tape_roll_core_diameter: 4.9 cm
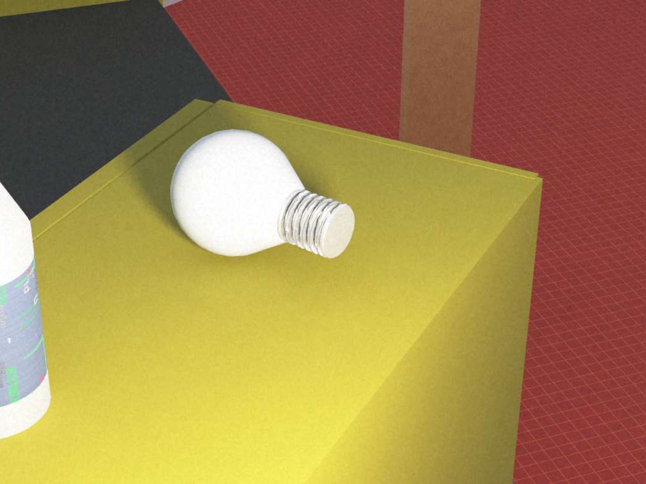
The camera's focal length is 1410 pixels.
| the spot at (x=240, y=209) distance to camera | 63 cm |
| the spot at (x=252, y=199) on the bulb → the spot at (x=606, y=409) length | 196.4 cm |
